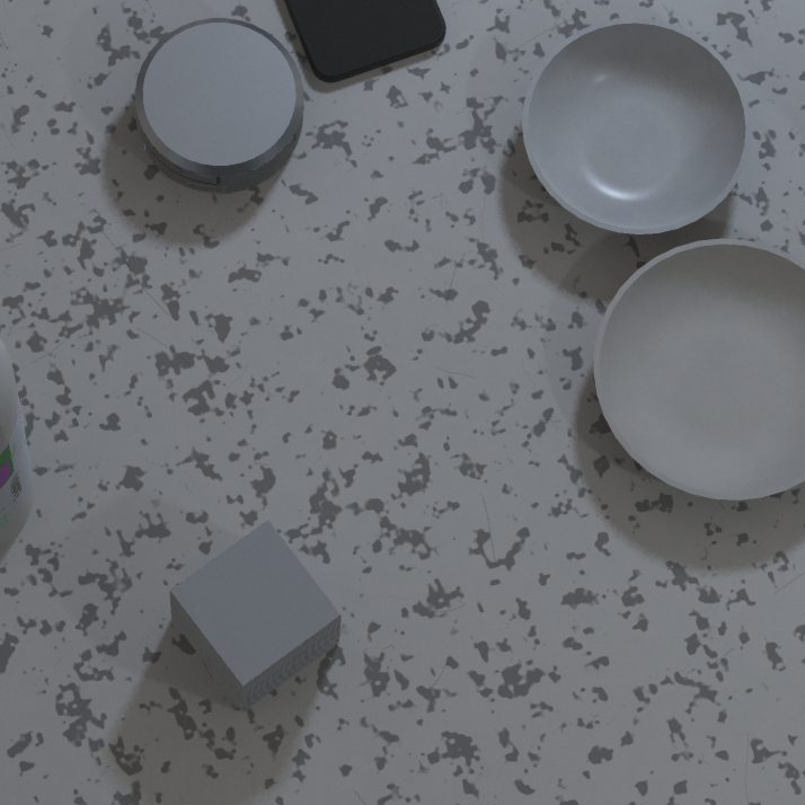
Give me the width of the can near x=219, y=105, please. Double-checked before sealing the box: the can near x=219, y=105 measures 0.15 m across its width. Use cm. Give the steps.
Physical size ~ 15.0 cm, as given
No estimate is needed, so the answer is 15.0 cm.
